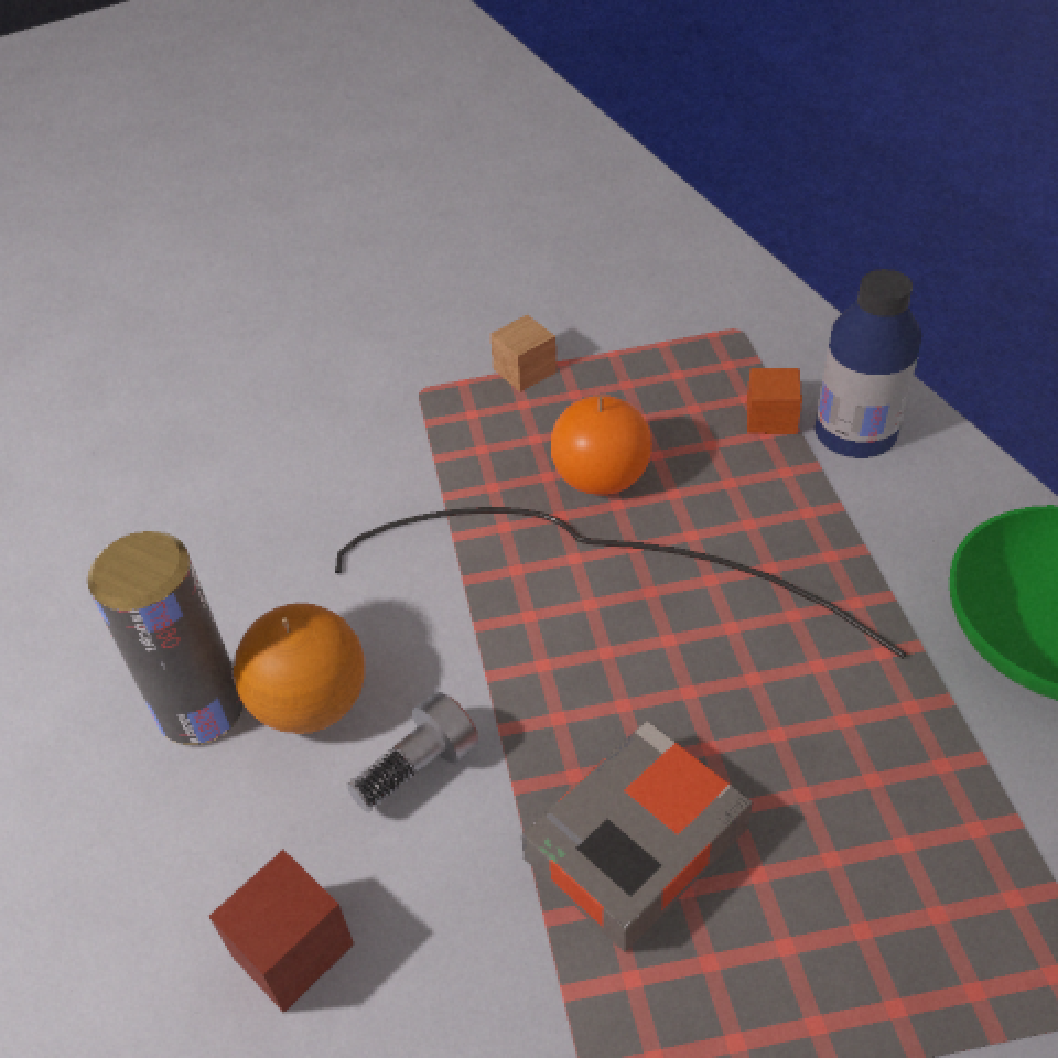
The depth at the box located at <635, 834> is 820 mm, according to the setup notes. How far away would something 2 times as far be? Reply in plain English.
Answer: It works out to 1640 mm.
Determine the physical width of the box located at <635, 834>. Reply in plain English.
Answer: 137 mm
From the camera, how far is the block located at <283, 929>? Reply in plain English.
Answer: 774 mm from the camera.
